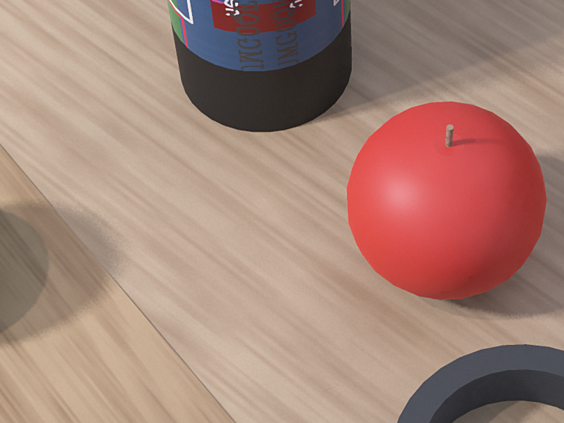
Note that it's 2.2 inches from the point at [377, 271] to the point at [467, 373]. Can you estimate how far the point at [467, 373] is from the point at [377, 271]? 2.2 inches
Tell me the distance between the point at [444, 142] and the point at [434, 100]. 4.2 inches
